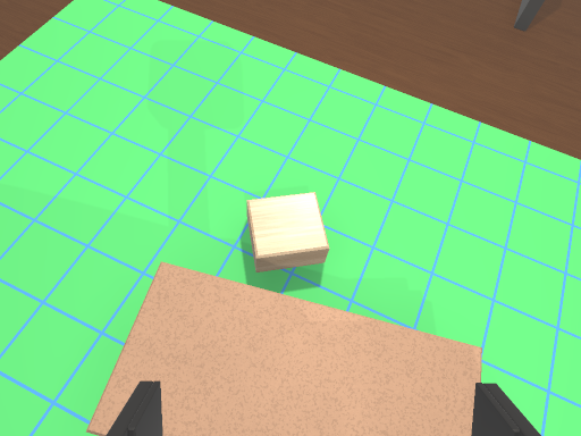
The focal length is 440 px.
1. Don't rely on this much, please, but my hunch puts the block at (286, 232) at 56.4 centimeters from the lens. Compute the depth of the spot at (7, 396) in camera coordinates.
18.7 centimeters.
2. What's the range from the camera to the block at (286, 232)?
21.5 centimeters.
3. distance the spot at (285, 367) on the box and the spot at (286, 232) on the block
7.2 centimeters.
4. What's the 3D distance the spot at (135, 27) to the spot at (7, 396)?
24.1 centimeters.
